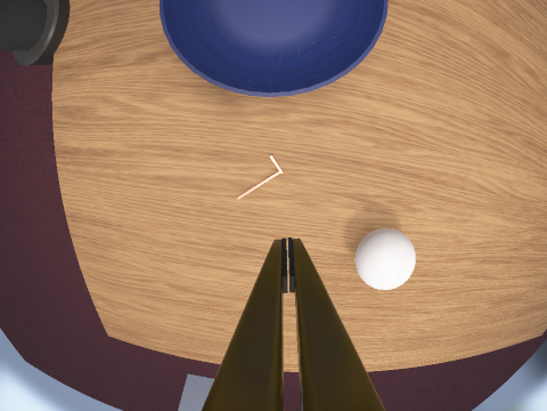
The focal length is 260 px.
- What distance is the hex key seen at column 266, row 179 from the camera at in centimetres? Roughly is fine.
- about 22 cm
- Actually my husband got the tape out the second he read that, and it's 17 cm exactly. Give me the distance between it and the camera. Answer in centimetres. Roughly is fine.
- 17 cm
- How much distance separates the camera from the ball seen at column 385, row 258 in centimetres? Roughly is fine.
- about 15 cm
